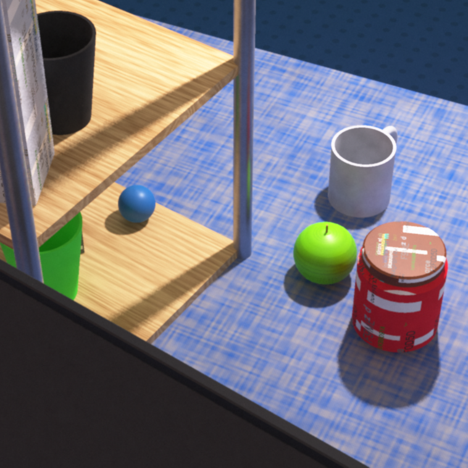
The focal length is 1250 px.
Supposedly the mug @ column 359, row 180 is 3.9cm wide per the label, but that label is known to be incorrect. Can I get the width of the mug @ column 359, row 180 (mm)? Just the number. 71
